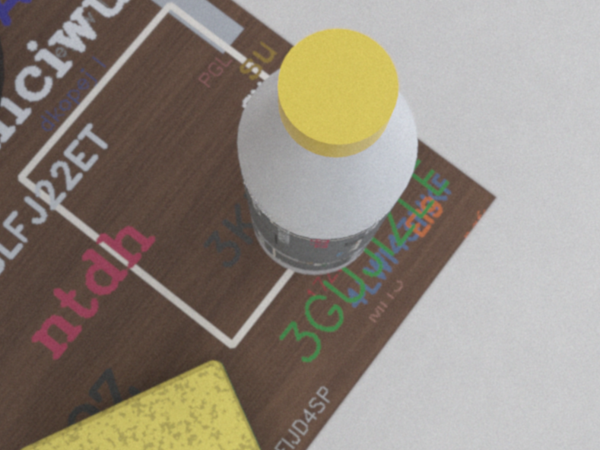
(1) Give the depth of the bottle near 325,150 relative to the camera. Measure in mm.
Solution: 214 mm.
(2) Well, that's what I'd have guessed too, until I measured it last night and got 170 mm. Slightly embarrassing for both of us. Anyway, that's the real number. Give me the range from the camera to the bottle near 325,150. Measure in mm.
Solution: 170 mm.
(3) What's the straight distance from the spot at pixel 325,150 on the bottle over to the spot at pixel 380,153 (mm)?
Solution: 21 mm.
